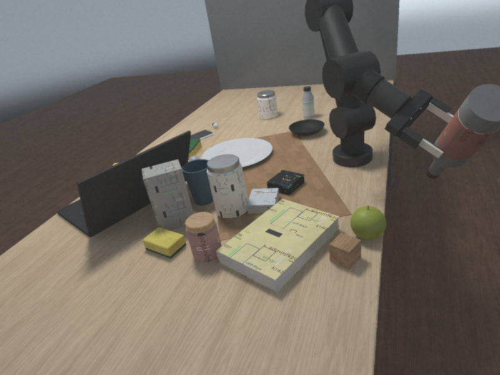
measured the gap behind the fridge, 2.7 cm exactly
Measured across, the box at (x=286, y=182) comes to 8 cm.
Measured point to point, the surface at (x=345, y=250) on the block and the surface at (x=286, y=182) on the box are 34 cm apart.
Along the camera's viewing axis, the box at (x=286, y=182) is 101 cm out.
